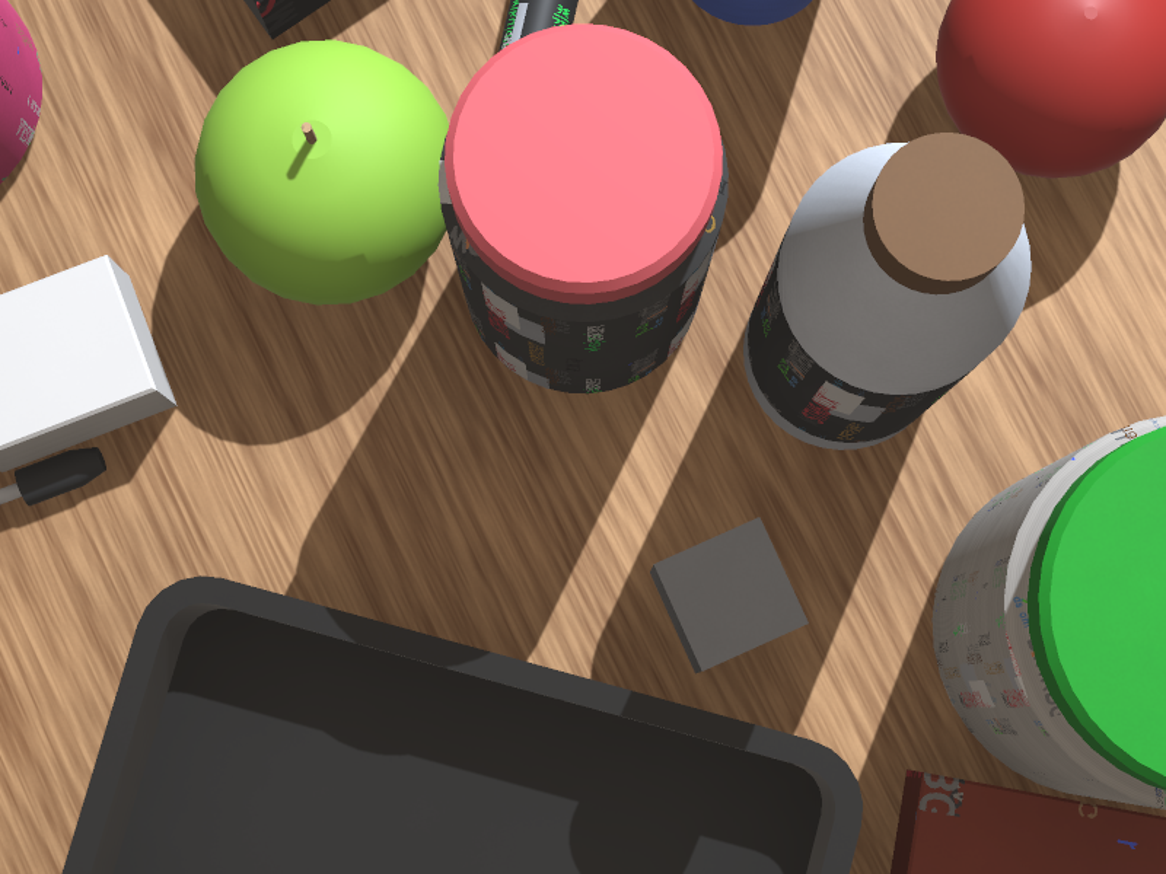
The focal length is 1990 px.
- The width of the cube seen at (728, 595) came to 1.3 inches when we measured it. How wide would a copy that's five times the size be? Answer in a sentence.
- That comes to 6.5 inches.
